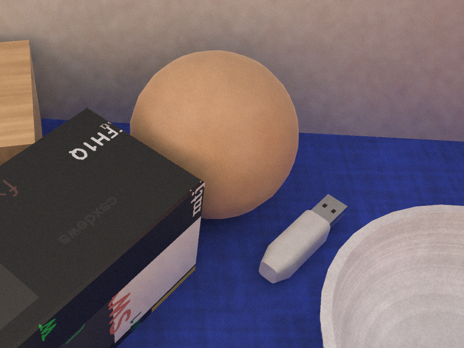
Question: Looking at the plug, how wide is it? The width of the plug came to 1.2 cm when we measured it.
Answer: 1.2 cm

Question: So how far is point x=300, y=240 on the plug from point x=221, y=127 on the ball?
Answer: 5.1 cm

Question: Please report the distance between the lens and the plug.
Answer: 20.9 cm

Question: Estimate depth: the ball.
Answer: 18.8 cm

